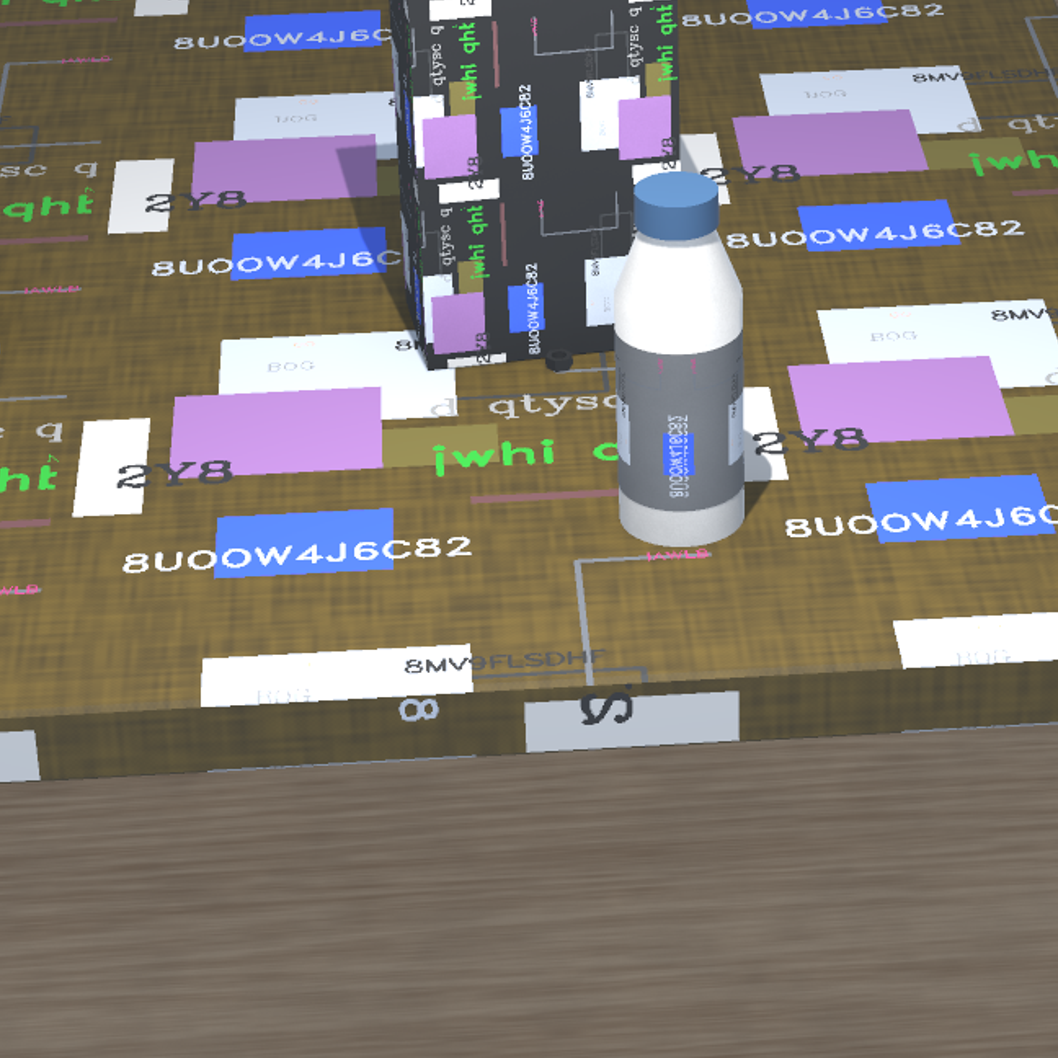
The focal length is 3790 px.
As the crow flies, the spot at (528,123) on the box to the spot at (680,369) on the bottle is 0.16 m.
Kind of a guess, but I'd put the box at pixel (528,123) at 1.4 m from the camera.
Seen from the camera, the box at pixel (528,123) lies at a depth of 1.46 m.
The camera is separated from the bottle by 1.35 m.
